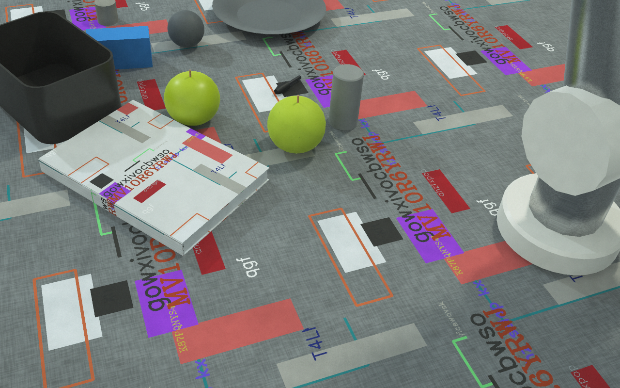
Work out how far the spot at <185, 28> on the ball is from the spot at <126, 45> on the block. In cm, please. 9
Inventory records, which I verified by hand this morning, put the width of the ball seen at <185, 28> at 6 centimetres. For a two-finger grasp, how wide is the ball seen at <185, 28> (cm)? 6
